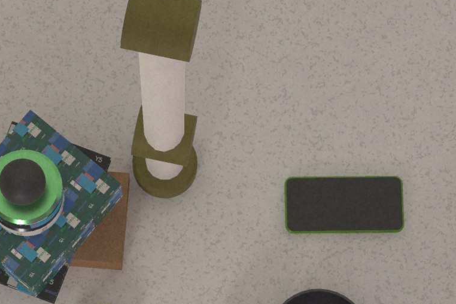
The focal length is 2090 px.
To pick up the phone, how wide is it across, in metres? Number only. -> 0.07
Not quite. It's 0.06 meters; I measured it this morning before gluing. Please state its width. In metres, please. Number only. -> 0.06
